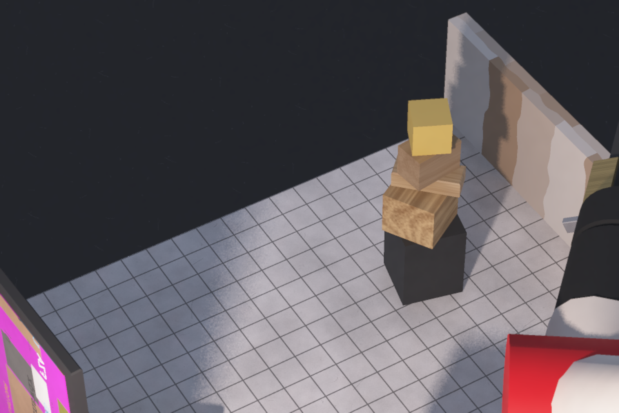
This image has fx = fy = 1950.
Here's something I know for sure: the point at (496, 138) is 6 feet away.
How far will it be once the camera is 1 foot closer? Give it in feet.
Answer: 5 feet.
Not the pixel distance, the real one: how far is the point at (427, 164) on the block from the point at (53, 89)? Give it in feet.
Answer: 5.5 feet.
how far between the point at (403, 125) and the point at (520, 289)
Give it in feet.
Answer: 4.7 feet.
